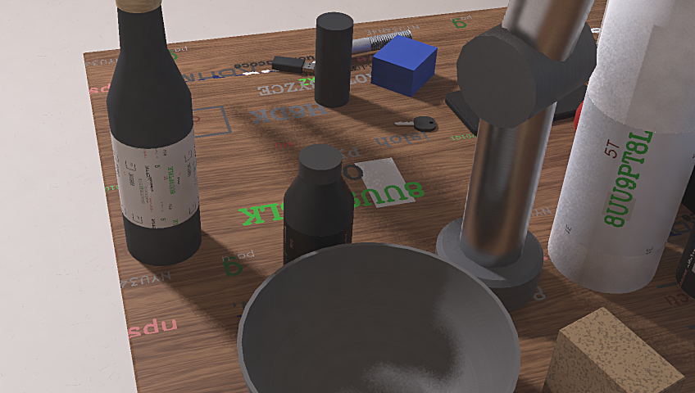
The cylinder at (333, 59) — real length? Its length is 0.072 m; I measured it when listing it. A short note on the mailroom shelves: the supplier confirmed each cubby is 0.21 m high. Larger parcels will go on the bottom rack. 0.072 m.
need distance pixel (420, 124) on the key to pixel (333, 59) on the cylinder 0.081 m.
